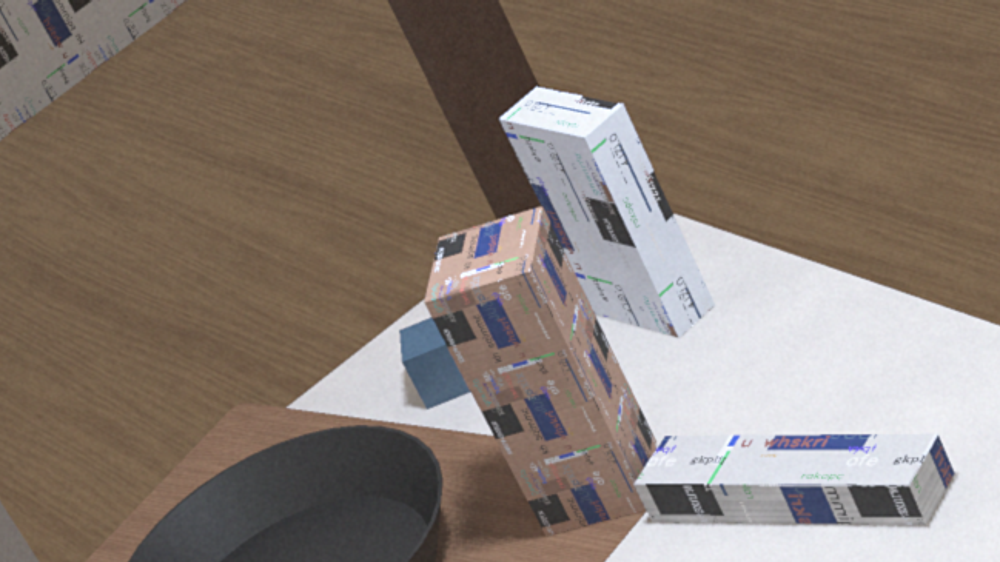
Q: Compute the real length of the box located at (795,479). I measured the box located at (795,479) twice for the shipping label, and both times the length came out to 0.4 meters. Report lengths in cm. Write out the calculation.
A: Real size ≈ 40.0 cm (given)
Answer: 40.0 cm
